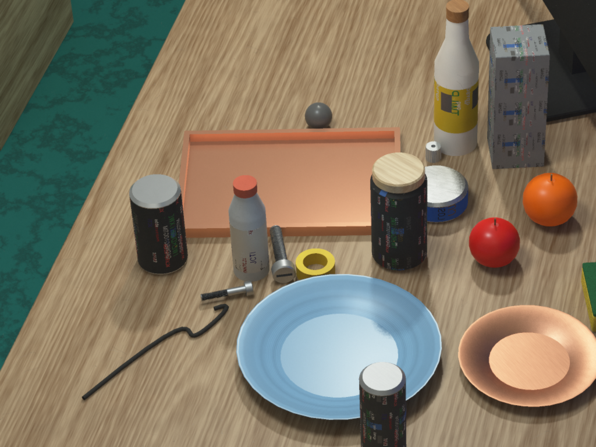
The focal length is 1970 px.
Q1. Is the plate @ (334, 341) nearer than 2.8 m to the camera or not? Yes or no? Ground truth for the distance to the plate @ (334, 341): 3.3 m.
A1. No

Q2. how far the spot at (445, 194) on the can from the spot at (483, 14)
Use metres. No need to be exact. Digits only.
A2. 0.6

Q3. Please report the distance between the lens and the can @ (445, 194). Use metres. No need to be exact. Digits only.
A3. 3.5

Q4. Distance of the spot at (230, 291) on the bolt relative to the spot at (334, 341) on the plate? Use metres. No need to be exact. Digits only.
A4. 0.2

